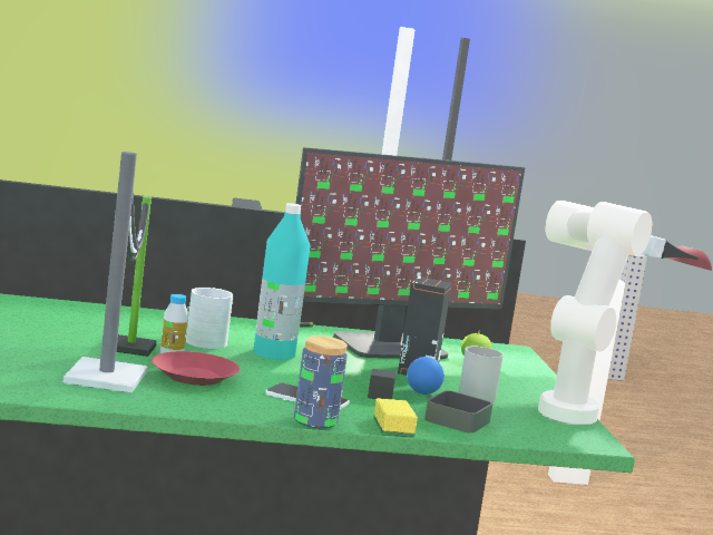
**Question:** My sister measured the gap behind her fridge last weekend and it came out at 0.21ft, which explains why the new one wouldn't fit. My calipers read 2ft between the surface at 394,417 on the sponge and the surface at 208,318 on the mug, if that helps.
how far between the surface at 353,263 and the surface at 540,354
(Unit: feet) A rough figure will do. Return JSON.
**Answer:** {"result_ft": 13}

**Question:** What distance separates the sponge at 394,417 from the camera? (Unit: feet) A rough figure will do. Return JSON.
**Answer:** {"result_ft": 8}

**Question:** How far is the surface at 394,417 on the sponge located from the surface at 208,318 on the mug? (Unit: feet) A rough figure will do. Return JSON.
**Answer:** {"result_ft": 2}

